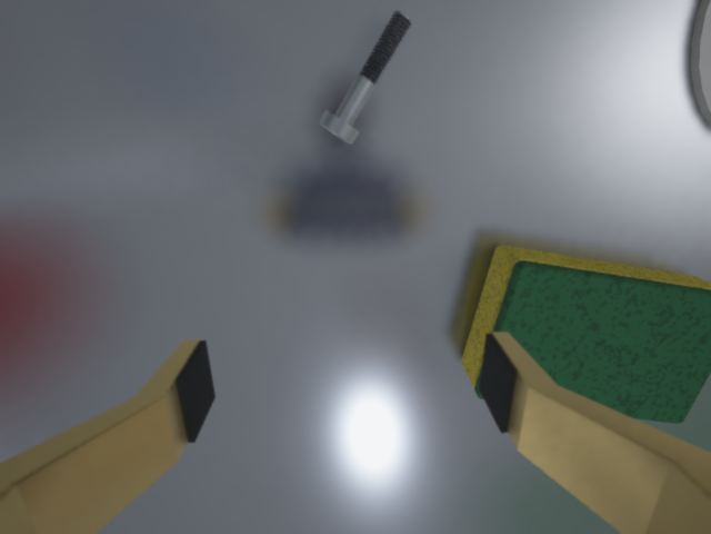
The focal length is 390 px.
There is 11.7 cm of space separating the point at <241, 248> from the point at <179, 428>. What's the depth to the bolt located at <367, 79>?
17.1 cm
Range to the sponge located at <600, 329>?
19.5 cm
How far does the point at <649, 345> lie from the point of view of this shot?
19.9 cm
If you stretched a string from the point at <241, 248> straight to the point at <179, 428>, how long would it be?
11.7 cm
